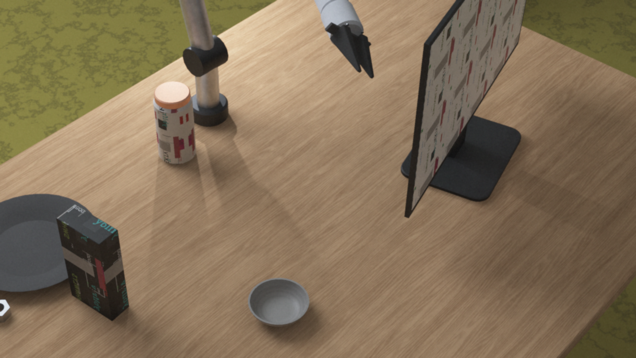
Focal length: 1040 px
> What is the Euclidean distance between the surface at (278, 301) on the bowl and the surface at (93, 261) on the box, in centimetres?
30 centimeters
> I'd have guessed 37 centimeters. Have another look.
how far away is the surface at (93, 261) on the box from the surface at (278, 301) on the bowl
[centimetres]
30 centimeters
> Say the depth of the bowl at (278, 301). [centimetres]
166 centimeters
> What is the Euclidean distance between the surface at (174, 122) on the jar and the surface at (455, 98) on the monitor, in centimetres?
49 centimeters
